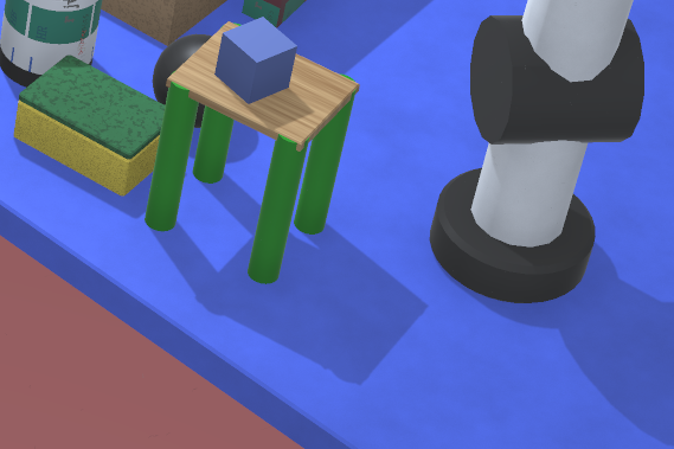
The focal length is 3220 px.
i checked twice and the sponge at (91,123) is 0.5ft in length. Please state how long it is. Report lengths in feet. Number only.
0.5
